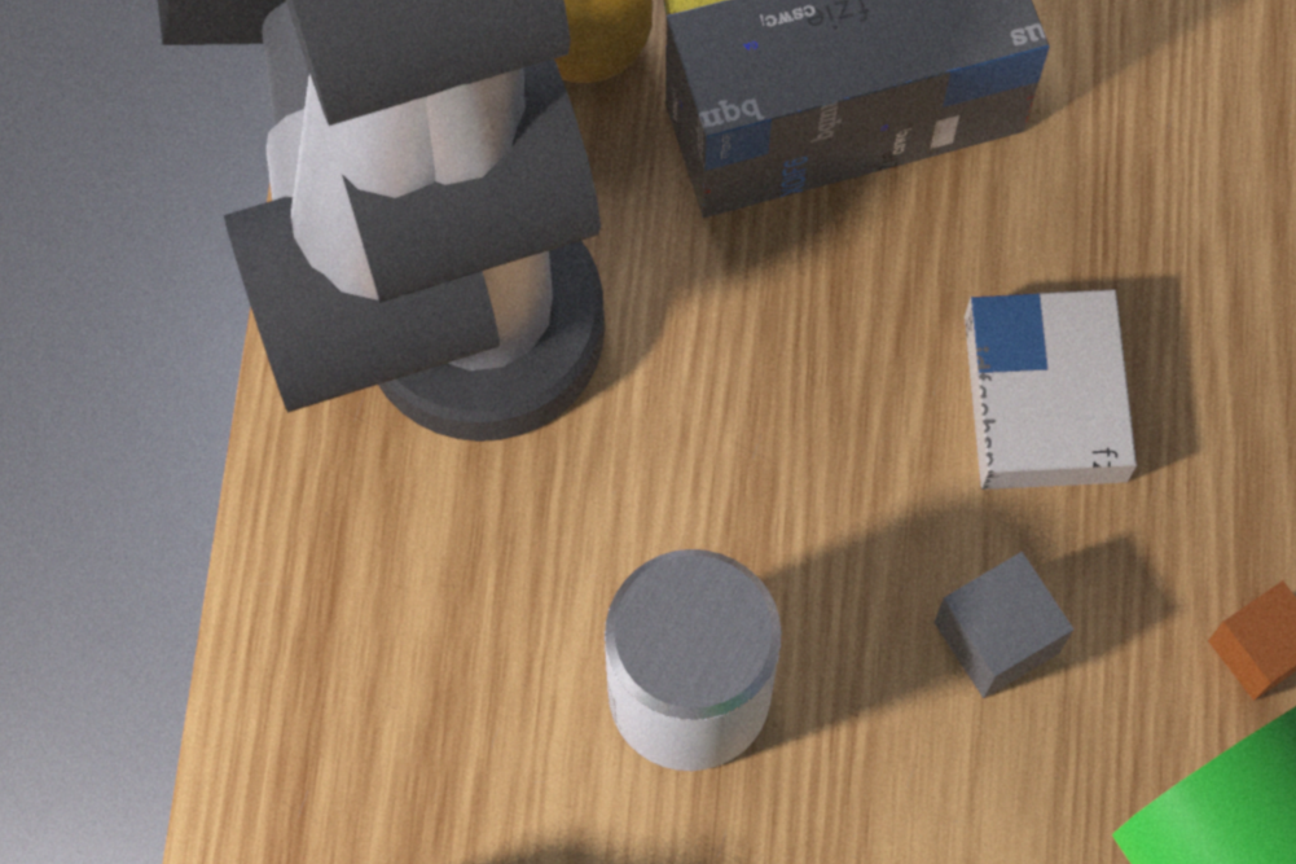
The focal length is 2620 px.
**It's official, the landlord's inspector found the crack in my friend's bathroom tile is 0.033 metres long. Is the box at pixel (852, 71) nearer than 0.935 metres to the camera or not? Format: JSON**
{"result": false}

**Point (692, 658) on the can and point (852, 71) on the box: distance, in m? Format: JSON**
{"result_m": 0.292}

